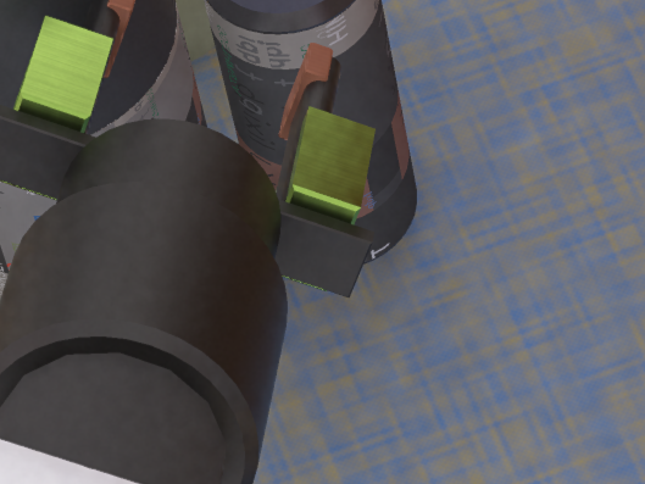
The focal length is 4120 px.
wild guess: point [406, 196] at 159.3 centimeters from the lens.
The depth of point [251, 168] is 106.1 centimeters.
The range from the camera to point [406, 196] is 132.9 centimeters.
